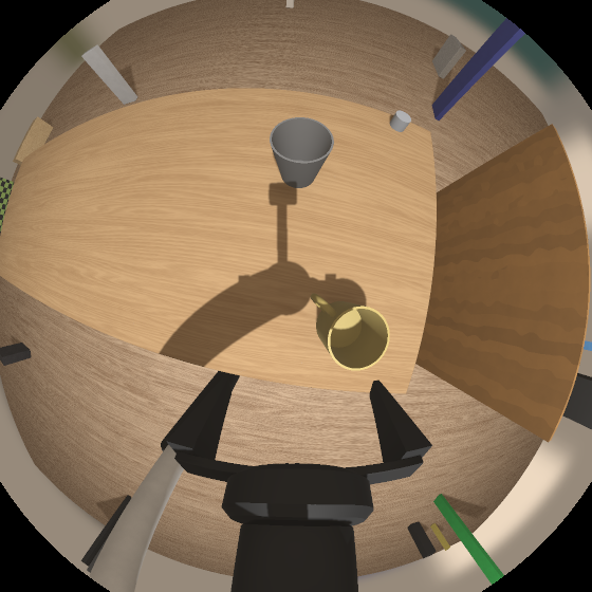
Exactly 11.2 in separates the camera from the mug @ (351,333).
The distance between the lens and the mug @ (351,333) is 11.2 in.
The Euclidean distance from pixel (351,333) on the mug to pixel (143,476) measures 60.8 in.
